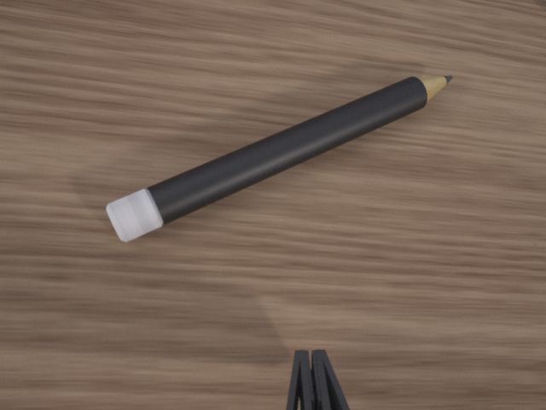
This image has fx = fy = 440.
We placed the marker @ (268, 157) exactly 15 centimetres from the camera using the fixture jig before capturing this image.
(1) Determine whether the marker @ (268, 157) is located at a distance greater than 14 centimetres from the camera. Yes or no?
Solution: yes
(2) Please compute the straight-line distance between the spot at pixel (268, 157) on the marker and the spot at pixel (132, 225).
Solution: 5 centimetres
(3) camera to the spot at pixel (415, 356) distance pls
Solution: 15.9 centimetres
